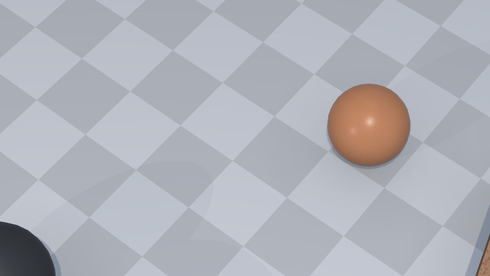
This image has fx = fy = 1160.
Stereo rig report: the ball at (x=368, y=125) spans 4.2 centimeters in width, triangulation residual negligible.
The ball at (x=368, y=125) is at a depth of 57.7 centimeters.
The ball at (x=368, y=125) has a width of 4.2 centimeters.
